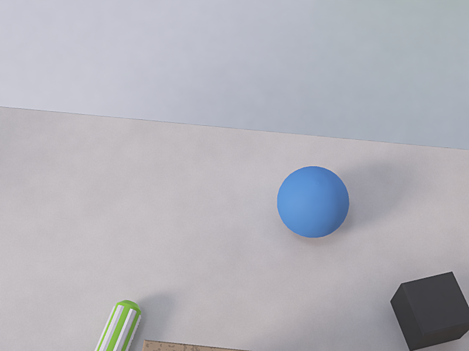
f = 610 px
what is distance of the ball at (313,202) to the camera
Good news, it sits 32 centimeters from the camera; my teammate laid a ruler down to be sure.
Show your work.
Depth = 32.0 cm (from the question)
There's nothing to calculate: the depth is 32.0 cm.
